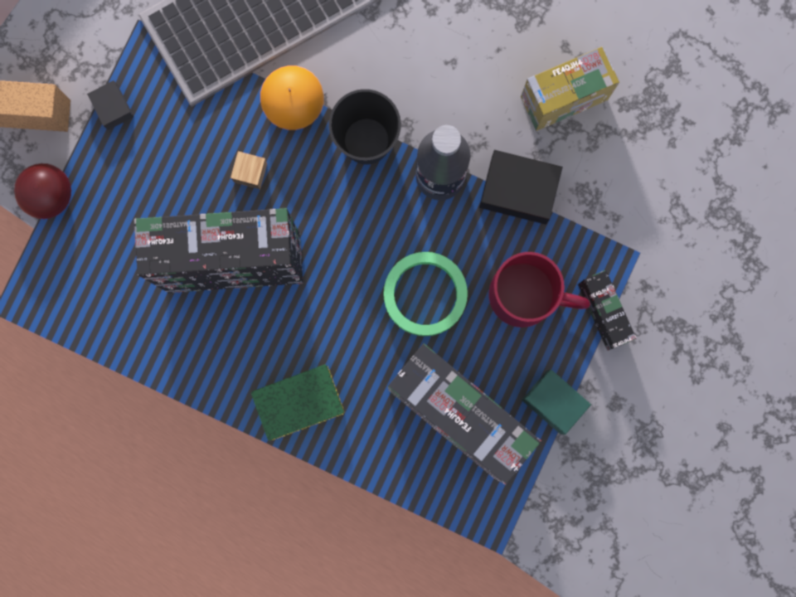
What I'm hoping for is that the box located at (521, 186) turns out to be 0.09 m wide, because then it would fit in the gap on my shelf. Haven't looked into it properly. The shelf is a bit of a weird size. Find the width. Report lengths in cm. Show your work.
Depth ≈ 172.5 cm
Edges: (486, 178), (555, 195)
Size in the image = √((555 - 486)² + (195 - 178)²) = 71 px
Focal length ≈ 1450 px
True size = depth × size in the image / focal length = 172.5 × 71 / 1450 = 8.4 cm
